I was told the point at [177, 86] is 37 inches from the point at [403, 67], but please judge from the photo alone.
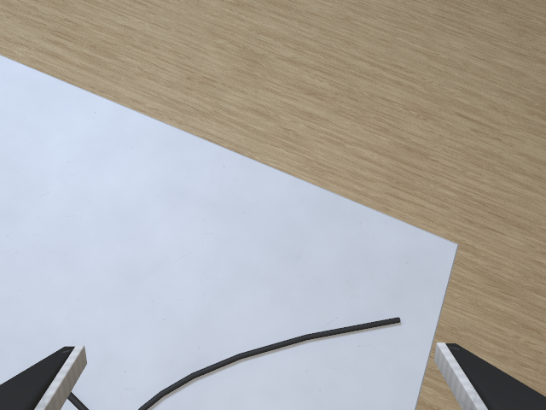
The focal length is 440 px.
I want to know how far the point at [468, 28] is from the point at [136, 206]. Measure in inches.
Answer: 69.7 inches
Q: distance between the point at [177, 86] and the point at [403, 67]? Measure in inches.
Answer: 33.6 inches
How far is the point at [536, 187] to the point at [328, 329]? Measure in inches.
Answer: 55.4 inches
